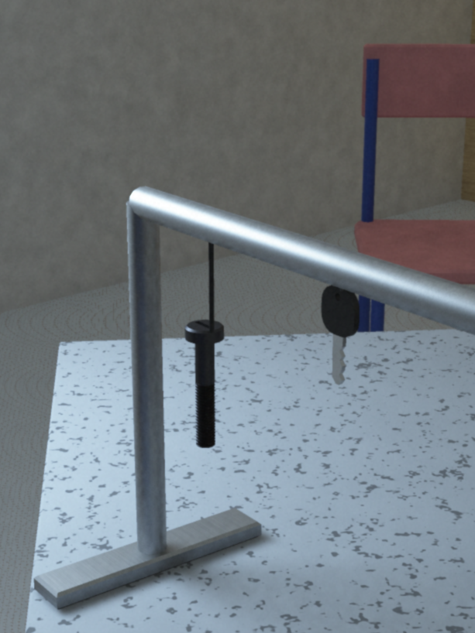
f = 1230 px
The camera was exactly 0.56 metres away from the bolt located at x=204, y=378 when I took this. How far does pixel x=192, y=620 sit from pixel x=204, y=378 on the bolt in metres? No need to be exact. 0.12 metres
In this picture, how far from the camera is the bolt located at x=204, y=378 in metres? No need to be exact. 0.56 metres
